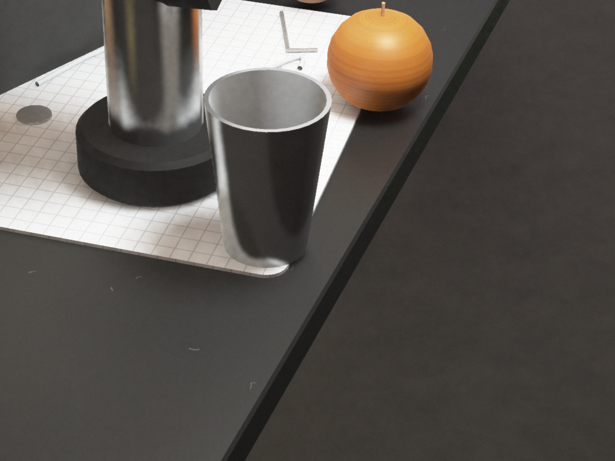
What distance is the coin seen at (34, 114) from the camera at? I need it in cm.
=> 104.8 cm.
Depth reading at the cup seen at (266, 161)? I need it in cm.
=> 85.4 cm.
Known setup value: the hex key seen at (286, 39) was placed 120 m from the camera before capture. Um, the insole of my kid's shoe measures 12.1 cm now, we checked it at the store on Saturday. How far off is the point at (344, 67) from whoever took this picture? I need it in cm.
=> 103.4 cm.
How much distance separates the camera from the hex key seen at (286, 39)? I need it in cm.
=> That 120 m doesn't fit this picture. I'd estimate 115.1 cm.
